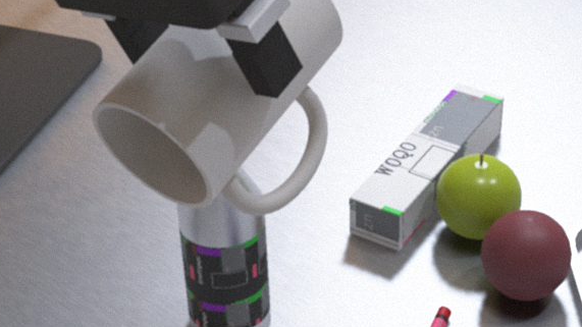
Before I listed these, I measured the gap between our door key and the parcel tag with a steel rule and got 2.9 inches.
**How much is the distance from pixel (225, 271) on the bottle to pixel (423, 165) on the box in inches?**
~8.8 inches

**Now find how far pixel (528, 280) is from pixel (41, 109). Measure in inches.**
~18.7 inches

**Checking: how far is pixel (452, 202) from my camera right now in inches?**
~38.6 inches

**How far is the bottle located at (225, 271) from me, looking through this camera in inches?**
~34.7 inches

